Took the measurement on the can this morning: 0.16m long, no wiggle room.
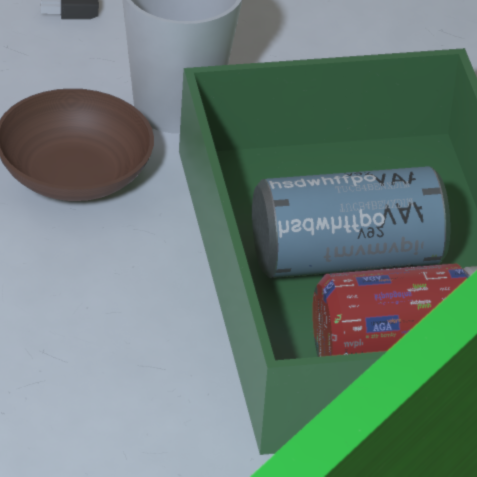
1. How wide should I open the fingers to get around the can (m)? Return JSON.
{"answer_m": 0.08}
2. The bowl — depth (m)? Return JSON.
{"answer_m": 2.52}
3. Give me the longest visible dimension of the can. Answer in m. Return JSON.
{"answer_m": 0.16}
